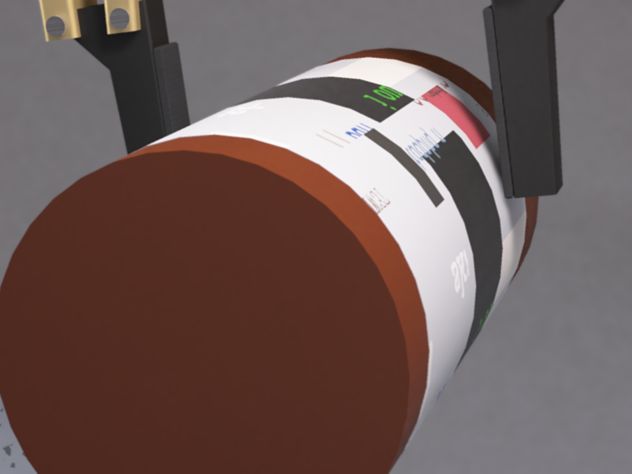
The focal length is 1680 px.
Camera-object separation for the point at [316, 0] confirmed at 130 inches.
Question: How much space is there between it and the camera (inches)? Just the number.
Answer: 130

